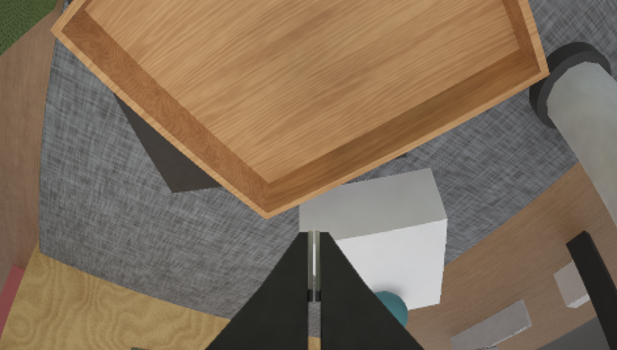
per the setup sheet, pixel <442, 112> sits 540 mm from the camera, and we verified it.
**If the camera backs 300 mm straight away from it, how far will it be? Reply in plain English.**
Going by the figure you gave, it's 840 mm.

